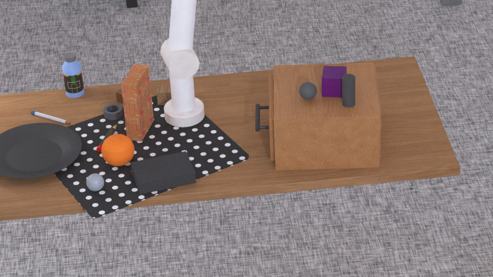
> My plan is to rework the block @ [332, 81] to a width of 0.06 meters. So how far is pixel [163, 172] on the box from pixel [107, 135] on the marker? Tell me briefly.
From pixel [163, 172] on the box to pixel [107, 135] on the marker it is 0.25 meters.
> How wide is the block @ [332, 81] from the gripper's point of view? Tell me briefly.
The block @ [332, 81] measures 0.05 meters across.
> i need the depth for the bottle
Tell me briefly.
The bottle sits 3.55 meters from the camera.
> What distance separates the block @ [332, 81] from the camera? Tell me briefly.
Along the camera's viewing axis, the block @ [332, 81] is 3.23 meters out.
